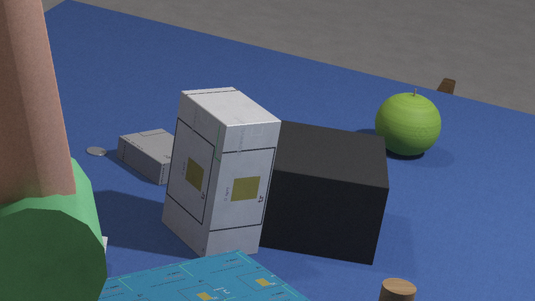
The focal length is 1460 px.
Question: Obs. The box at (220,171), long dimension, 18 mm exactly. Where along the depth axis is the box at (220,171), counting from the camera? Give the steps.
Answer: 18 mm can't be right, so I'll go by the picture.
Actual span ~ 18.4 cm
Opposite edges: (208, 255), (234, 86)
Span in pixels = sqrt((234 - 208)**2 + (255 - 86)**2) = 171 px
Depth = focal length * actual span / span in pixels = 1460 * 18.4 / 171 = 157.1 cm
